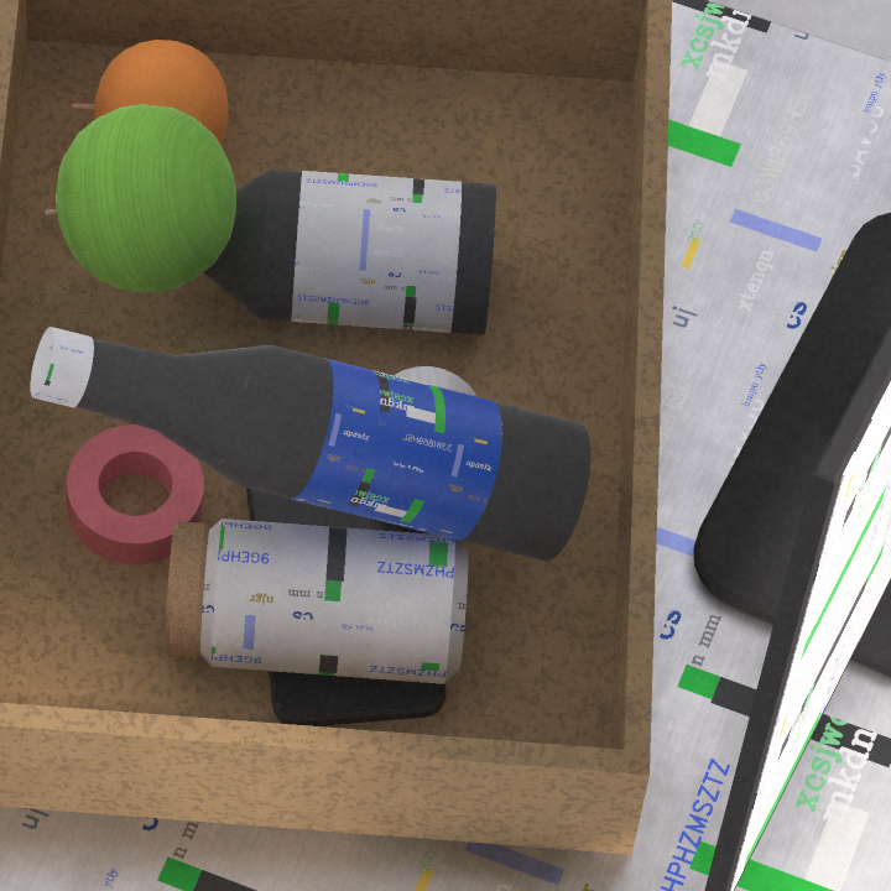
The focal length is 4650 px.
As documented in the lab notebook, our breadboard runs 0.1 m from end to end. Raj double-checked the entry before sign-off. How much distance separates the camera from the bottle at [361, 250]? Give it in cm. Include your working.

Physical span ≈ 11.4 cm
Edge pixels: (229, 241), (492, 259)
Apparent span = √((492 - 229)² + (259 - 241)²) = 264 px
Distance = focal length · physical span / apparent span = 4650 · 11.4 / 264 = 200.8 cm
